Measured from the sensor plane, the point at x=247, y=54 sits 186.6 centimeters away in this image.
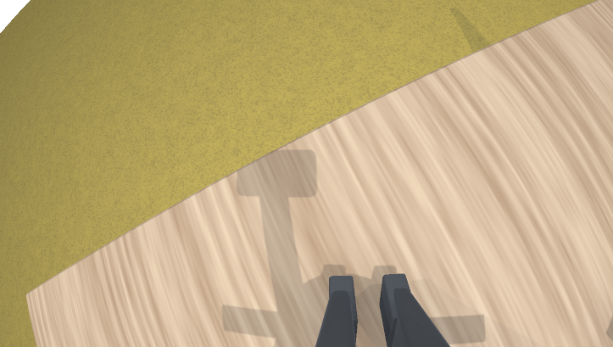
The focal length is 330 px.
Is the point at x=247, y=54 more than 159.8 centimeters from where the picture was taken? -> yep
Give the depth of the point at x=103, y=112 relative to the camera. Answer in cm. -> 205.2 centimeters
